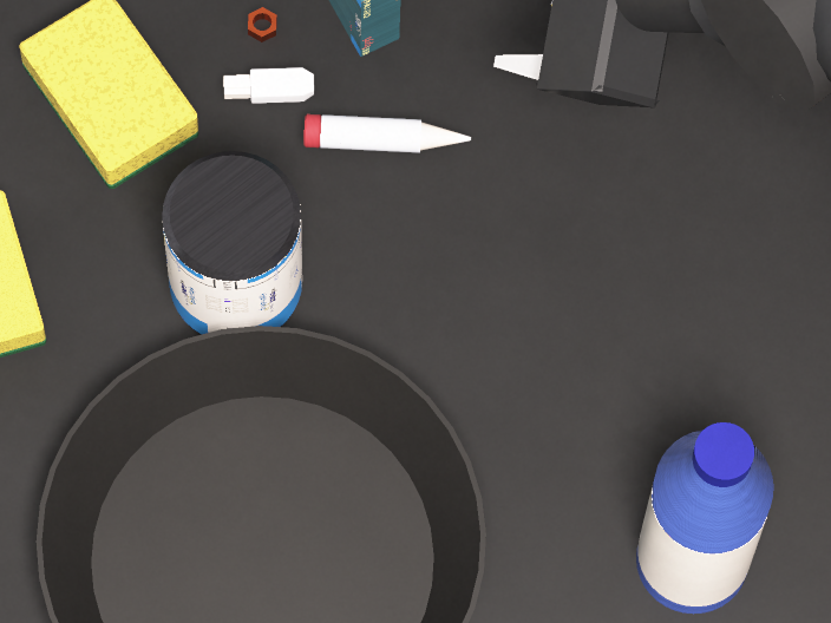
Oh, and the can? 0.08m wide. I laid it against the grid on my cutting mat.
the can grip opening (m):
0.08
